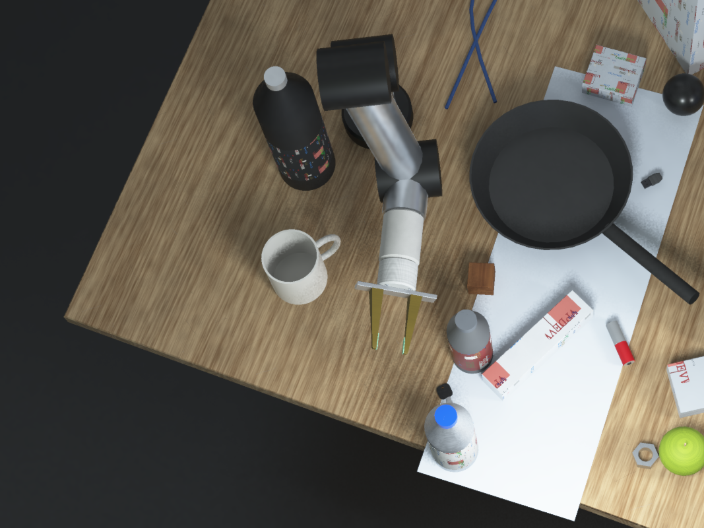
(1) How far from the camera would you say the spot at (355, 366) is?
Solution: 2.6 metres.
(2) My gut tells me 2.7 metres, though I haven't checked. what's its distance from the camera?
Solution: 2.6 metres.
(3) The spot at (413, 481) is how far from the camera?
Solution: 3.5 metres.
